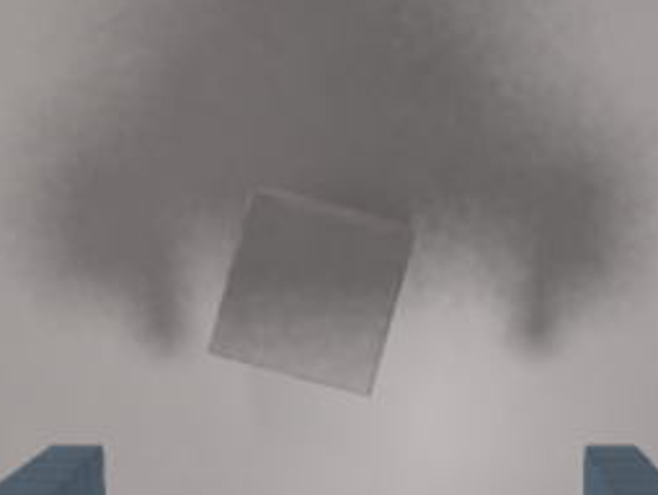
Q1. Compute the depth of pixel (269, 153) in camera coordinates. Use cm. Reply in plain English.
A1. It's about 17.8 centimeters away.

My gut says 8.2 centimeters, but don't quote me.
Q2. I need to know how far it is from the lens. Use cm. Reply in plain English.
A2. Depth: 17.8 centimeters.

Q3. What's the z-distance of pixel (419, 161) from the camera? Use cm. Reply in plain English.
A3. Approximately 17.5 centimeters.

